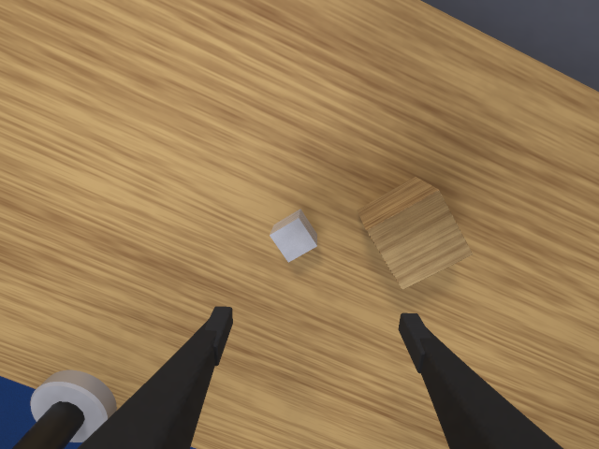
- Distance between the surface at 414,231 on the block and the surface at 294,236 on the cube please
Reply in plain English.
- The distance is about 9.5 cm.
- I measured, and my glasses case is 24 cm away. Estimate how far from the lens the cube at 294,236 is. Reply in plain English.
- Somewhere near 26.7 cm.
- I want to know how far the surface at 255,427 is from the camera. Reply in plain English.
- The surface at 255,427 sits about 37.6 cm away.
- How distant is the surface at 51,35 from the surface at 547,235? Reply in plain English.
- They're about 45.6 cm apart.
